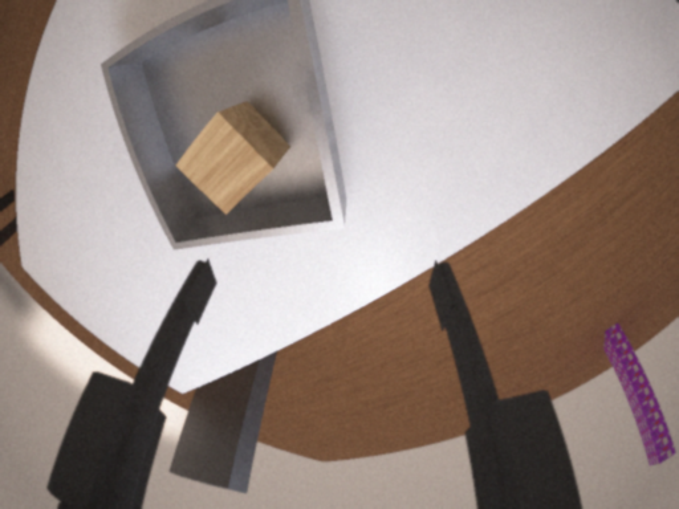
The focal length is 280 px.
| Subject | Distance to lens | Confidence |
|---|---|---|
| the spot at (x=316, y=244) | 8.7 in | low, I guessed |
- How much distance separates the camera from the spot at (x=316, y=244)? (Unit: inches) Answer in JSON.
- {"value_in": 11.4}
